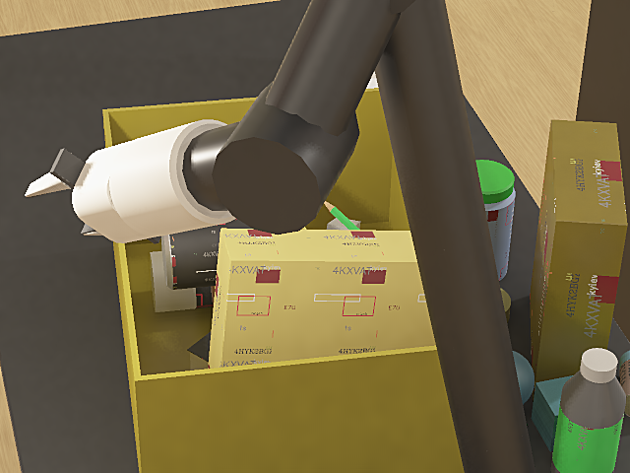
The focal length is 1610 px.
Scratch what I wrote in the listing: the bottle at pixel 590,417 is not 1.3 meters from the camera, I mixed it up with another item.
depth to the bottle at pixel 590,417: 1.37 meters
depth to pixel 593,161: 1.46 meters
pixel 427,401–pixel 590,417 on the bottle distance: 0.14 meters
